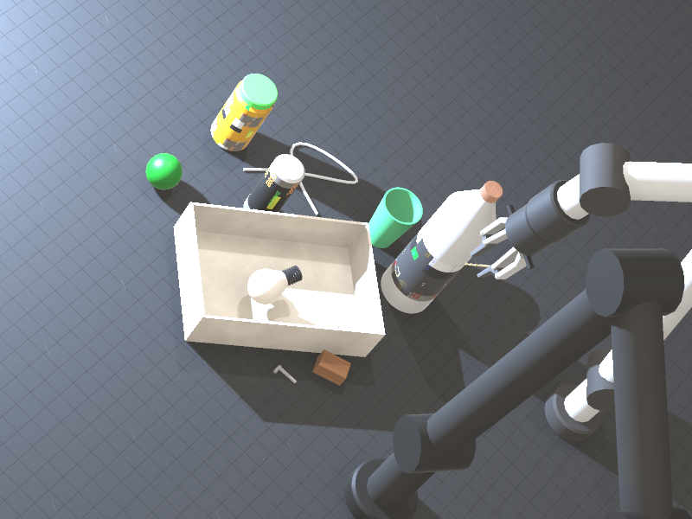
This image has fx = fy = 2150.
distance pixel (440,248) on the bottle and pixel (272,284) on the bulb approximately 0.26 m
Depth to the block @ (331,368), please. approximately 3.29 m
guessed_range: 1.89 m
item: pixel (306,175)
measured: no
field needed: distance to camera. approximately 3.49 m
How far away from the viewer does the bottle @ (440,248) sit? approximately 3.29 m
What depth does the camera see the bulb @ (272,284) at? approximately 3.27 m
